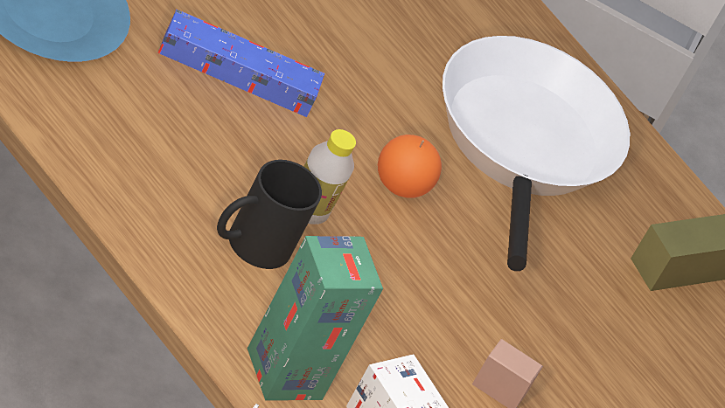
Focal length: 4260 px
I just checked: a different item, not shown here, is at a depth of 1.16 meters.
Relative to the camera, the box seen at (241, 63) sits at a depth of 4.93 meters.
